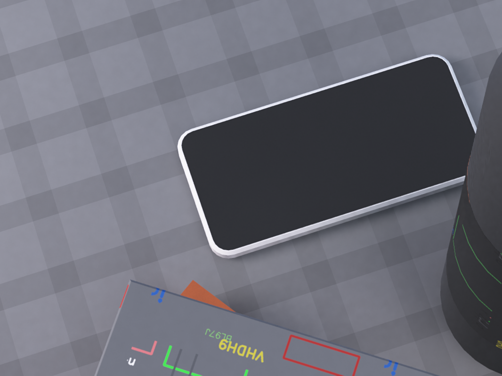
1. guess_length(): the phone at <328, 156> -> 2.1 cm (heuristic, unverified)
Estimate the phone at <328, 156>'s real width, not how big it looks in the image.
Roughly 7.2 cm
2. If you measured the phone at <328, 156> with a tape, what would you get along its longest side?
Roughly 14.7 cm
